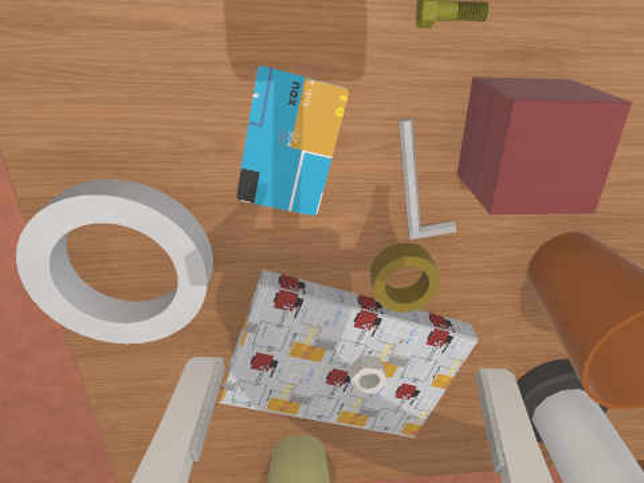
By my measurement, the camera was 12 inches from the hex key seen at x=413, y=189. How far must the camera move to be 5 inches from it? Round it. Going by the figure you gave, it's 7 inches.
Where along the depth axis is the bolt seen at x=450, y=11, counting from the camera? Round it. The depth is 10 inches.
